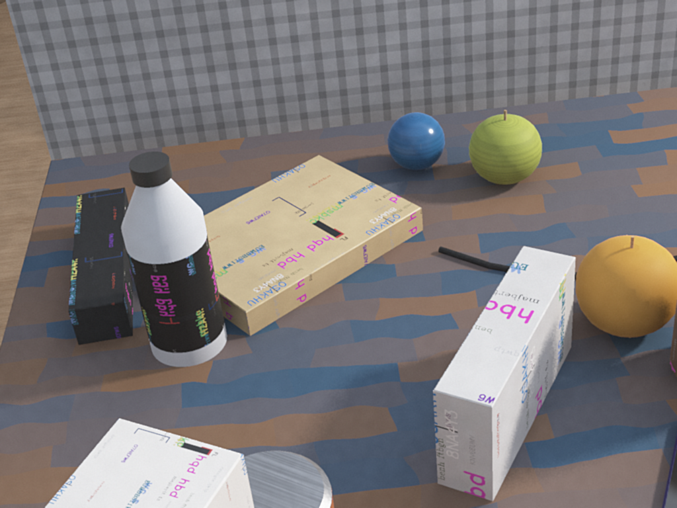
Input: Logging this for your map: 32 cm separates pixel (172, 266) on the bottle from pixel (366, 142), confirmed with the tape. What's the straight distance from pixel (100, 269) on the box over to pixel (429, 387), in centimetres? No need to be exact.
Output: Straight line: 26 cm.
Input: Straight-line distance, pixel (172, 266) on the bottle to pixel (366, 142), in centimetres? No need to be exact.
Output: Straight line: 32 cm.
